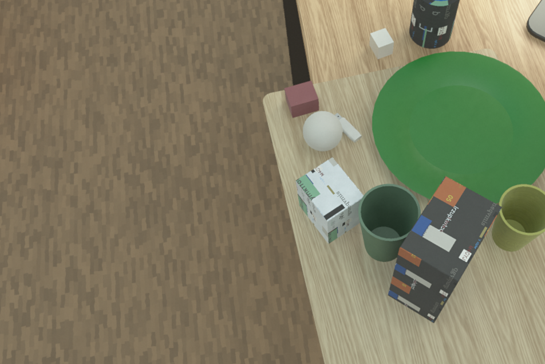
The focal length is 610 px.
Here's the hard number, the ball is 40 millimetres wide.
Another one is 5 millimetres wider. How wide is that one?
45 millimetres
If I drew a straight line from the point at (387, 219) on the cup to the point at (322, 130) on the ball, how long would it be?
112 millimetres
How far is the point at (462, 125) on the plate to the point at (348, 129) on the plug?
124 millimetres
